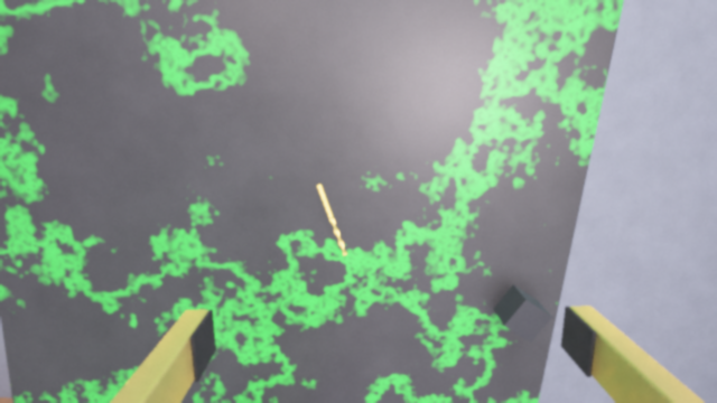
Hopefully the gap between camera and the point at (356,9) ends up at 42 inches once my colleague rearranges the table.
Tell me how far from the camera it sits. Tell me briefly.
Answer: Maybe 14.6 inches.
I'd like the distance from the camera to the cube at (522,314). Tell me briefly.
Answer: 16.1 inches.
